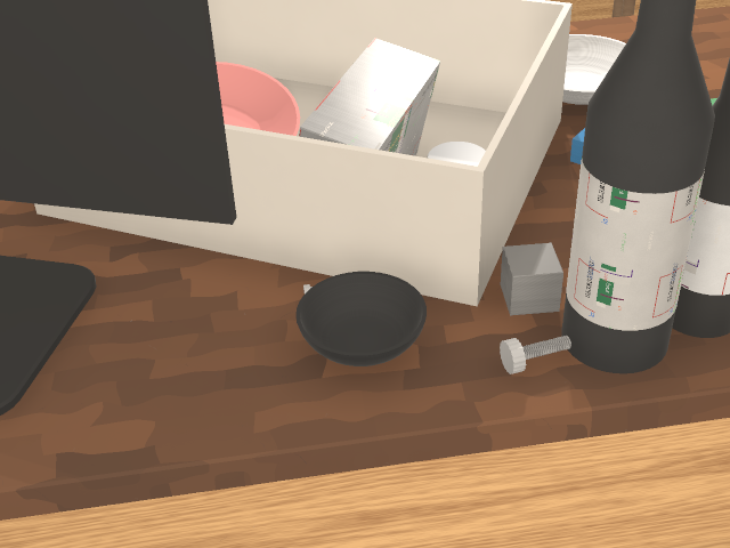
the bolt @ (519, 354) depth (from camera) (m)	0.692
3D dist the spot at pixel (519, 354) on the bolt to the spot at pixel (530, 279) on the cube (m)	0.069
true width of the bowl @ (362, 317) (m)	0.091
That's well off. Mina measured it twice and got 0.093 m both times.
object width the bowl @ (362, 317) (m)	0.093
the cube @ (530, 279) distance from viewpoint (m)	0.748
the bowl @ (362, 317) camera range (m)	0.766
